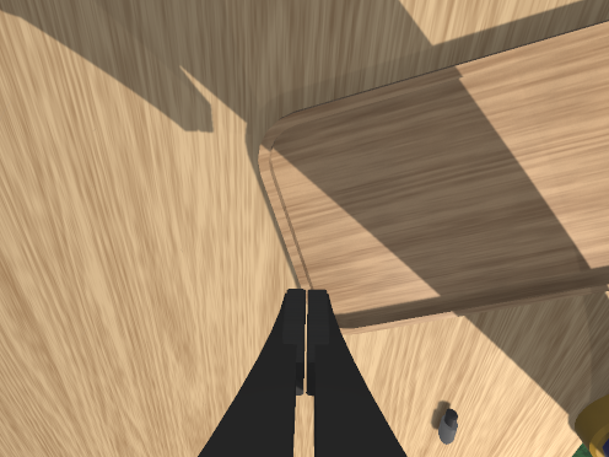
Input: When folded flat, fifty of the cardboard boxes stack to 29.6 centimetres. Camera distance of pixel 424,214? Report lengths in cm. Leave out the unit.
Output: 18.4
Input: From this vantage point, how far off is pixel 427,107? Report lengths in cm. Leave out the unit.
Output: 15.4
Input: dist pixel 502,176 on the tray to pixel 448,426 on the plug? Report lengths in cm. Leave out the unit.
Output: 23.8
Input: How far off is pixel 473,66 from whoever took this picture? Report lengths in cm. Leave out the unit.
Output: 13.6
